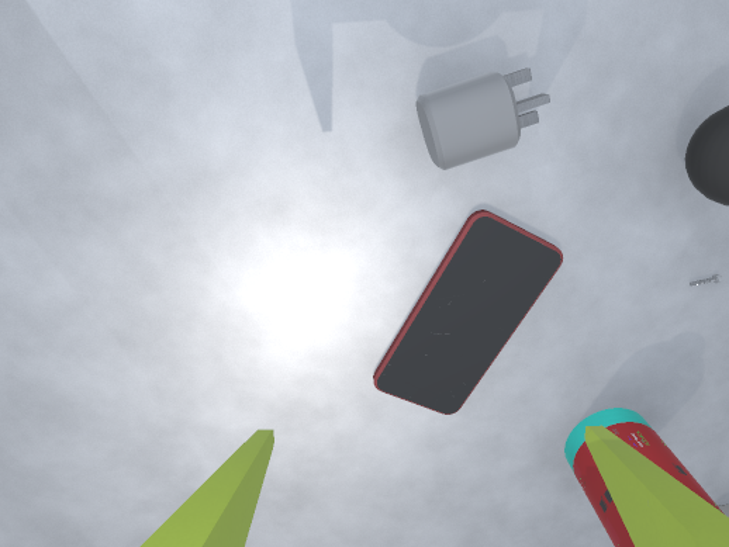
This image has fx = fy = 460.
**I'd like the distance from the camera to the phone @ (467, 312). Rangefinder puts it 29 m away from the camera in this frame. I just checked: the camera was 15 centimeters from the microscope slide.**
Roughly 28.8 centimeters. The 29 m figure must have the wrong number or unit.

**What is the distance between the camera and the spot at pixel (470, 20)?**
About 22.5 centimeters.

